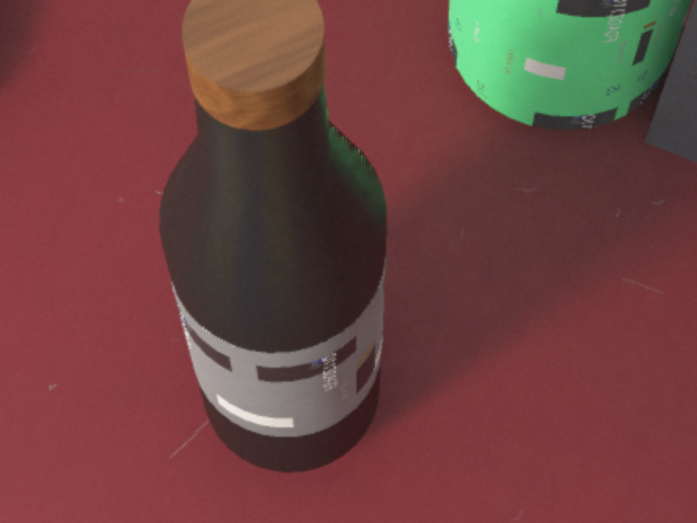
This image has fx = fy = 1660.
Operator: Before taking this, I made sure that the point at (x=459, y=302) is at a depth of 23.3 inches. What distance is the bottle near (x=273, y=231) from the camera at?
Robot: 16.2 inches from the camera.
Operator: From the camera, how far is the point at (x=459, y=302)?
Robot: The depth is 23.3 inches.
